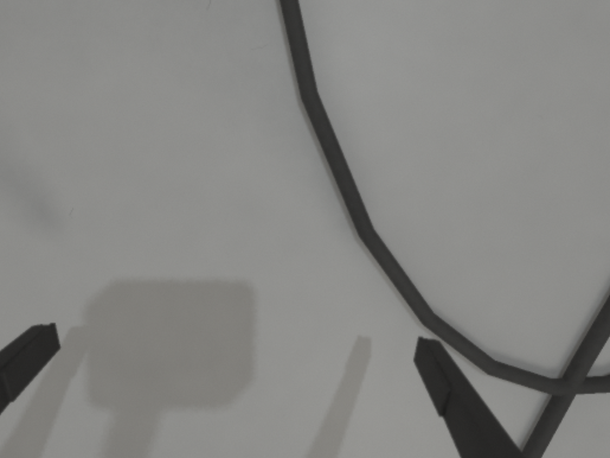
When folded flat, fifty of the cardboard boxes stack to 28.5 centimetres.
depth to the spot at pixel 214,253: 11.7 centimetres
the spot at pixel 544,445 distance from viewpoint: 13.1 centimetres
